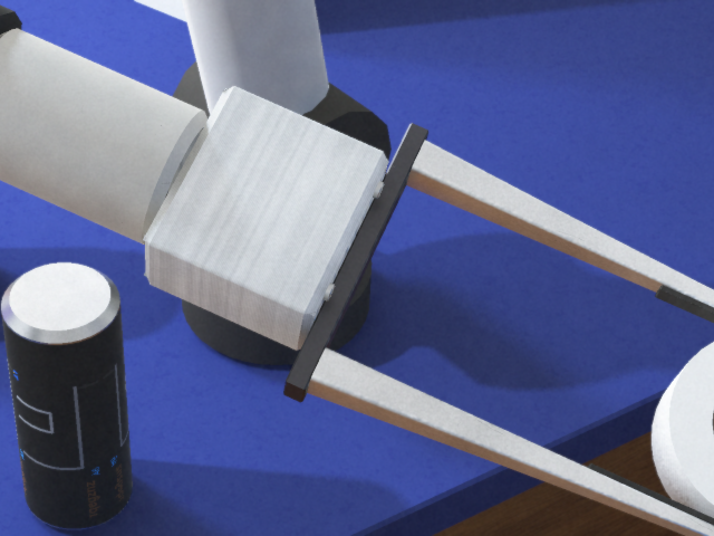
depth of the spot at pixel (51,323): 79 cm
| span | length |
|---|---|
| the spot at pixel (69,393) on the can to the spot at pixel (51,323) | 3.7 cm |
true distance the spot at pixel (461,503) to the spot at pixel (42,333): 24.6 cm
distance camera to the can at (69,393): 80.4 cm
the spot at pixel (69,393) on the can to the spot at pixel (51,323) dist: 3.7 cm
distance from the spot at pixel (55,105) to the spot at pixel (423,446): 47.1 cm
